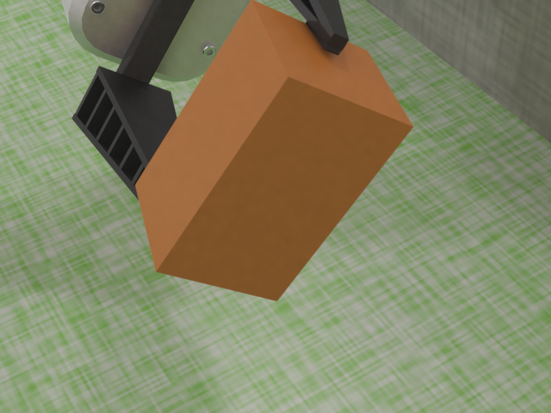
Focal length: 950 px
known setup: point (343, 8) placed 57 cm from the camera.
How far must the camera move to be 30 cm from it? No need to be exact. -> 27 cm
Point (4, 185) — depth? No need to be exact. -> 47 cm
